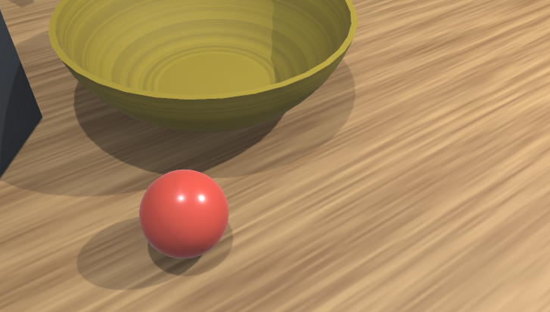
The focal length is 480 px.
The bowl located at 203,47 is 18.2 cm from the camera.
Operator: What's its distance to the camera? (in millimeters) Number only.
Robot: 182
